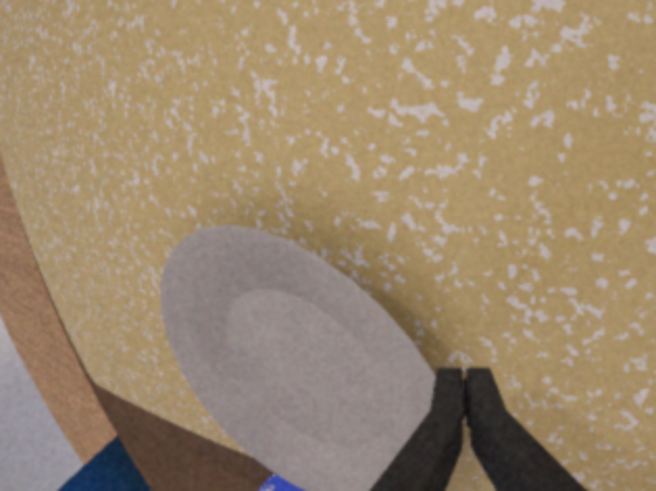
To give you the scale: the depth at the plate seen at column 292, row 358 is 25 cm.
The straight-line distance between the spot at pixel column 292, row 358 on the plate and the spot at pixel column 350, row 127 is 13 cm.
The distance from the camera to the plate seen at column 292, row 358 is 25 cm.
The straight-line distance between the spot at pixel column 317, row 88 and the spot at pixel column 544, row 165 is 9 cm.
